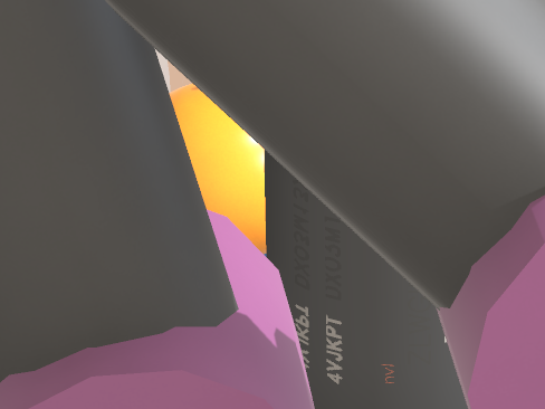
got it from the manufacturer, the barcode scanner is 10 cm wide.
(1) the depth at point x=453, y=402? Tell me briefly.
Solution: Along the camera's viewing axis, point x=453, y=402 is 99.6 cm out.
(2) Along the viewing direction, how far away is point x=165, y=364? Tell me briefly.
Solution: The camera is separated from point x=165, y=364 by 72.3 cm.
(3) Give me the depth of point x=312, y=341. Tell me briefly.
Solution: Point x=312, y=341 sits 100.1 cm from the camera.
